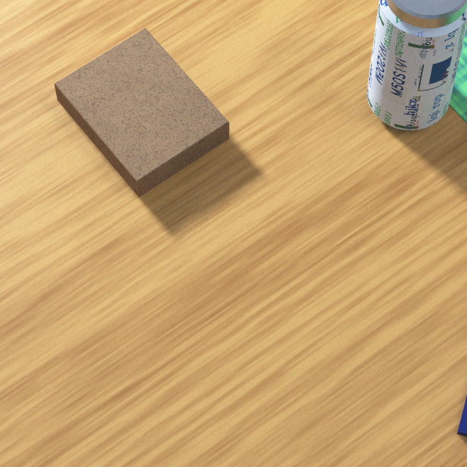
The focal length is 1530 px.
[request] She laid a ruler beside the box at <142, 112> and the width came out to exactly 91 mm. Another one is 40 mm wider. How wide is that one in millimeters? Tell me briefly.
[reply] Going by the figure you gave, it's 131 mm.
